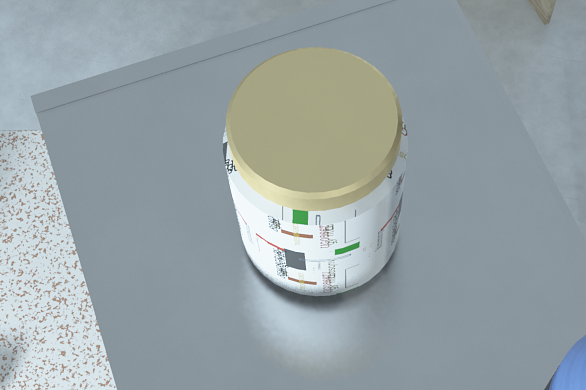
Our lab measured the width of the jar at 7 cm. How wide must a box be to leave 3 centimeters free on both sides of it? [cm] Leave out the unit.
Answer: 13
